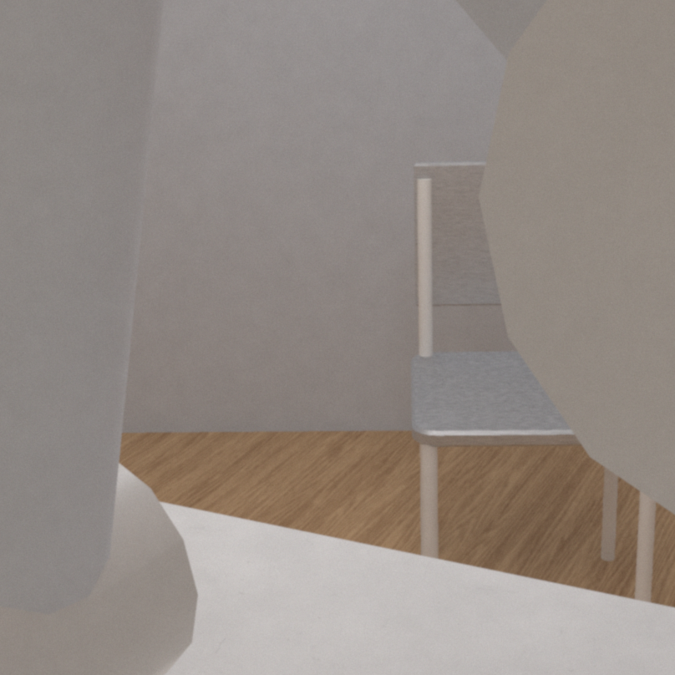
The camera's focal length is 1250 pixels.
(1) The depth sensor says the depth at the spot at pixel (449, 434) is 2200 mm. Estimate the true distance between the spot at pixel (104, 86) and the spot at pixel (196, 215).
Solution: 2902 mm
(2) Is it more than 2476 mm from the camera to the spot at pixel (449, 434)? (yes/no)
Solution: no
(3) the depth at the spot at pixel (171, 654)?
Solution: 512 mm
